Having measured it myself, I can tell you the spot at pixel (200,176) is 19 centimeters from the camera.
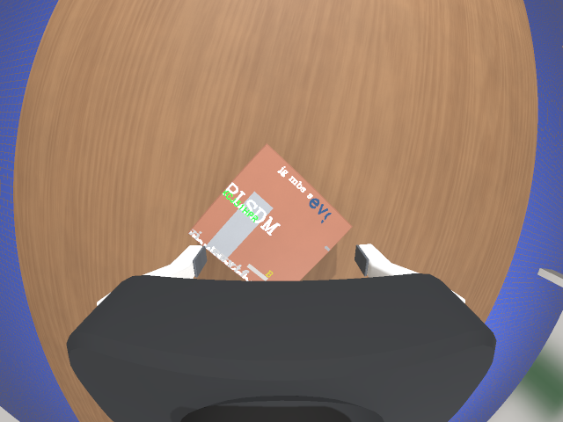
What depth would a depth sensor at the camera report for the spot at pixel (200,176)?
Seen from the camera, the spot at pixel (200,176) lies at a depth of 19 centimeters.
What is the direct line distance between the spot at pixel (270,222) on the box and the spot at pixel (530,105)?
The straight-line distance between the spot at pixel (270,222) on the box and the spot at pixel (530,105) is 41.4 centimeters.
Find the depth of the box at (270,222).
The depth at the box at (270,222) is 16.7 centimeters.
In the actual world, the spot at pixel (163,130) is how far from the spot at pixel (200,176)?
The spot at pixel (163,130) and the spot at pixel (200,176) are 5 centimeters apart.
